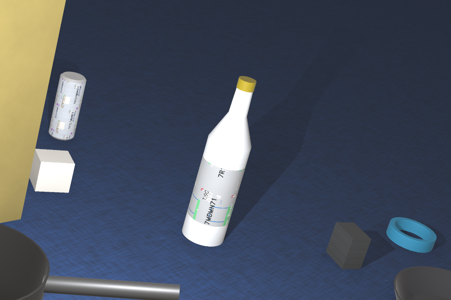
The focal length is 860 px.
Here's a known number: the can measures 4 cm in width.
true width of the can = 4 cm
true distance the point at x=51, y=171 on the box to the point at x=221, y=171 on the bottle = 24 cm
